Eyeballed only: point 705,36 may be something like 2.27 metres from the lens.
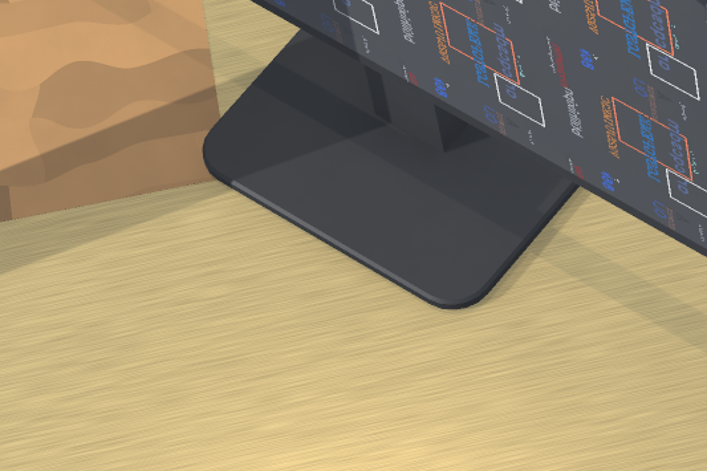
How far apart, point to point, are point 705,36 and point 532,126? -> The vector from point 705,36 to point 532,126 has a length of 0.25 metres.
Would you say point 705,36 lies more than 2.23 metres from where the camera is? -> yes
